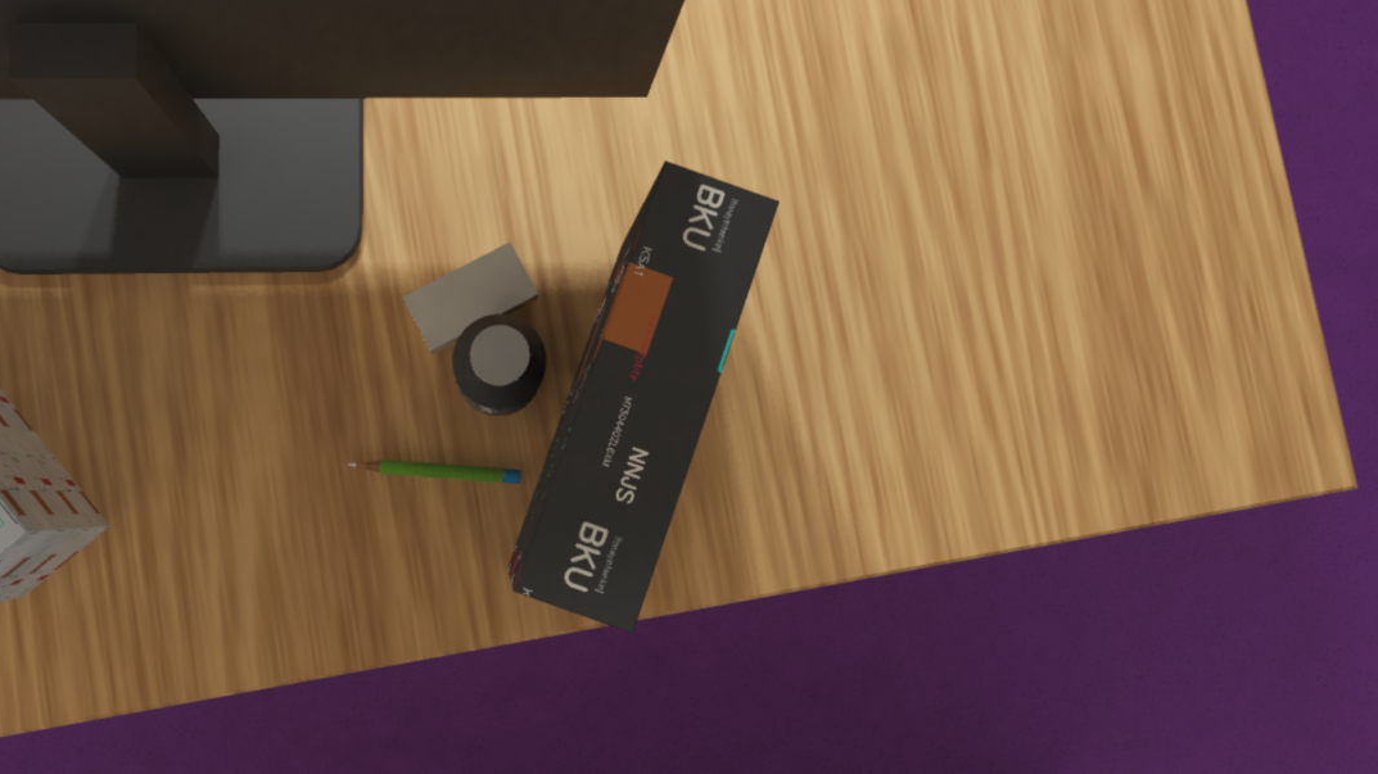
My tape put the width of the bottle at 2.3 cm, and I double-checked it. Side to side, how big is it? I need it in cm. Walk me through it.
True size = 2.3 cm, as given
No estimate is needed, so the answer is 2.3 cm.
